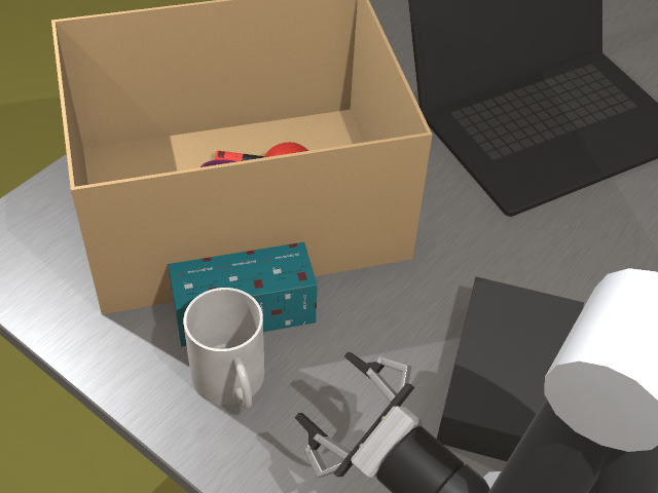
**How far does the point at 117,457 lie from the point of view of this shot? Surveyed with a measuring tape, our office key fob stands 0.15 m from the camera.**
1.92 m

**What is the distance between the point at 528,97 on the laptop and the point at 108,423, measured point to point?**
0.782 m

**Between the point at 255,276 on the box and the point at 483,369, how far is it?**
0.283 m

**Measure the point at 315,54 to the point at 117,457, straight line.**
0.995 m

